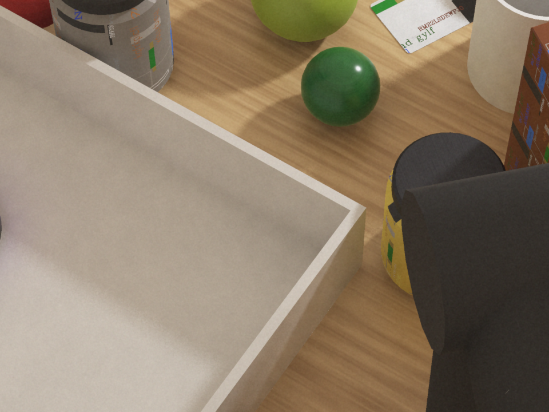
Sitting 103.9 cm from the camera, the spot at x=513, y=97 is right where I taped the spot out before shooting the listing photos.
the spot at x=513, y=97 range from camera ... 103.9 cm
